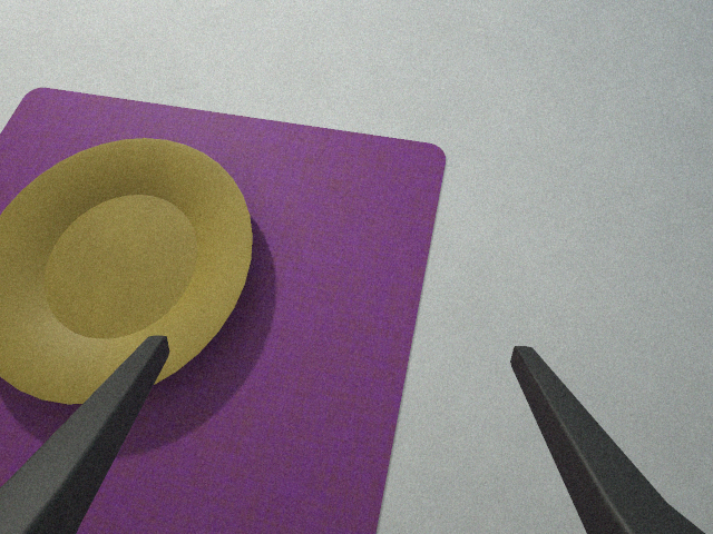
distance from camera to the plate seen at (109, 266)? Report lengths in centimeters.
27
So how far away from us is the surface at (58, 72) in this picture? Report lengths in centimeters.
34.2
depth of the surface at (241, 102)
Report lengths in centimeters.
32
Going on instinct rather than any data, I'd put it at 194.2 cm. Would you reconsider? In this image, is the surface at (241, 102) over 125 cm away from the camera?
nope
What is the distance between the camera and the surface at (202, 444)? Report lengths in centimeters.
23.2
